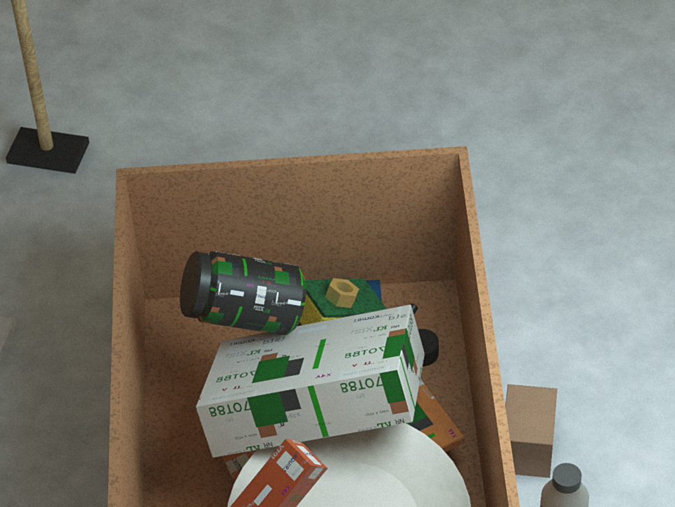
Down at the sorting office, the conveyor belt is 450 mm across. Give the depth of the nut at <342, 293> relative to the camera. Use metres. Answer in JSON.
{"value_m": 2.21}
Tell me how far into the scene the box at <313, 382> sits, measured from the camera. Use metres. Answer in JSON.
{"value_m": 2.02}
